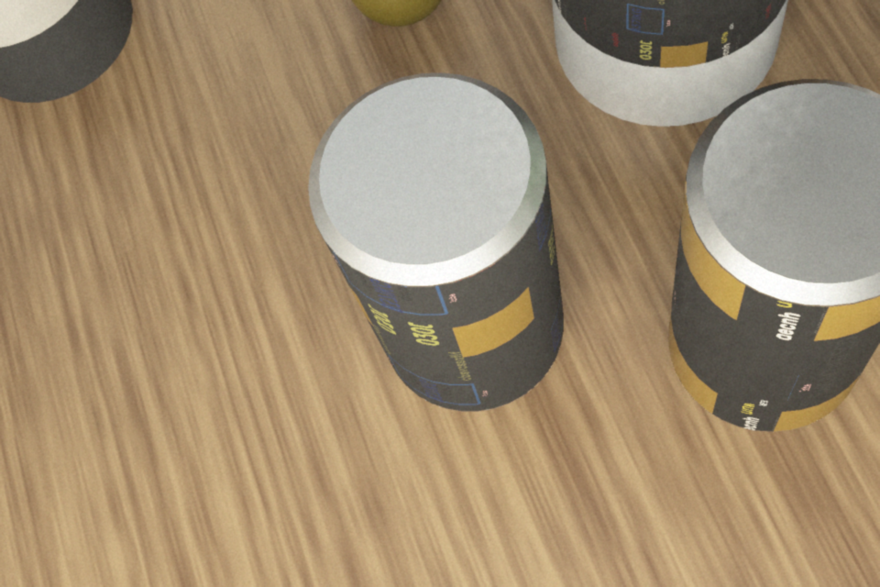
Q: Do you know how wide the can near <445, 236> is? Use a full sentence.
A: Width-wise, the can near <445, 236> comes in at 6 centimetres.
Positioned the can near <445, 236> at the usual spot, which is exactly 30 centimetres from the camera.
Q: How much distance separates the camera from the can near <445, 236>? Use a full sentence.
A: The can near <445, 236> sits 30 centimetres from the camera.
